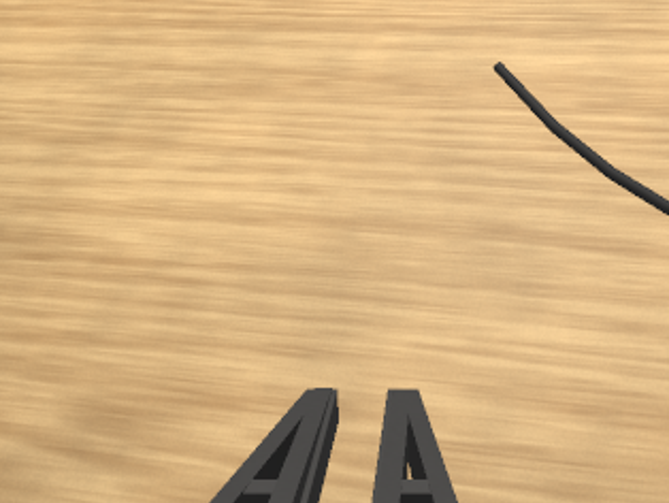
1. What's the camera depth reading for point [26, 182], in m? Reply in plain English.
Estimated at 0.33 metres.
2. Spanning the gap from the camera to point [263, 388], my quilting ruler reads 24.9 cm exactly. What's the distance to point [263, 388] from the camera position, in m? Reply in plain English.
It's 0.249 metres away.
